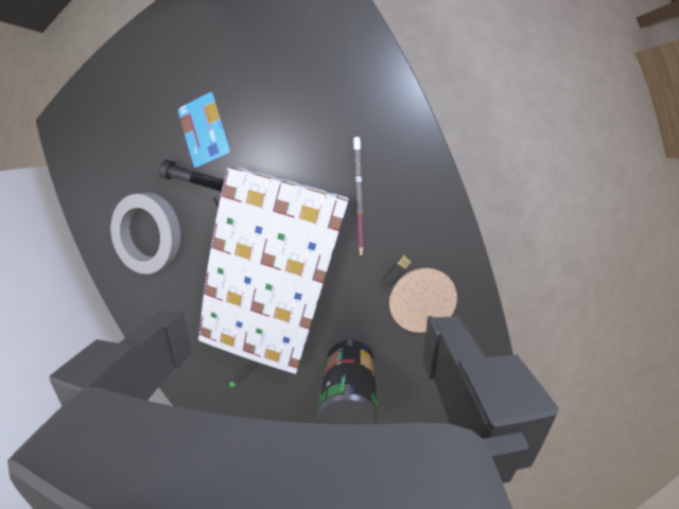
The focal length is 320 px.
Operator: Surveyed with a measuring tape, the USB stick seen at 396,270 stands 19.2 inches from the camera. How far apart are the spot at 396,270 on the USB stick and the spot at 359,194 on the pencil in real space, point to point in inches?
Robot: 5.1
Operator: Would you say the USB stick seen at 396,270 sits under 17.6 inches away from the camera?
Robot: No.
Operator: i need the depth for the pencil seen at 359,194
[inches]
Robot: 18.3
